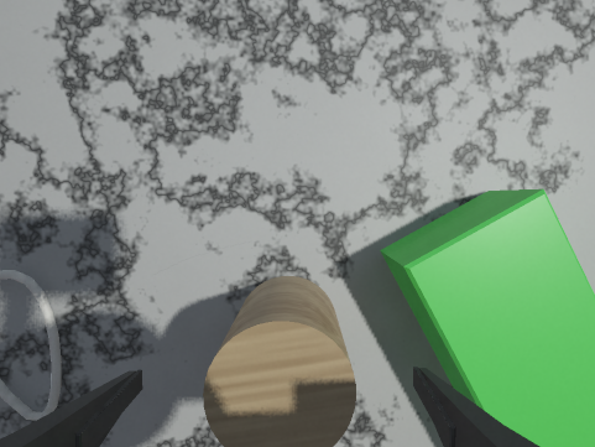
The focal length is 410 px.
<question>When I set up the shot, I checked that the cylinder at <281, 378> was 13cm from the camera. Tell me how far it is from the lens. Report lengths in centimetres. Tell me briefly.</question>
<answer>13cm from the camera.</answer>
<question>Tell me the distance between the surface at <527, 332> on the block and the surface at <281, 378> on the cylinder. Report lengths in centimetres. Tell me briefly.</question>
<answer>It comes to 9.7cm.</answer>
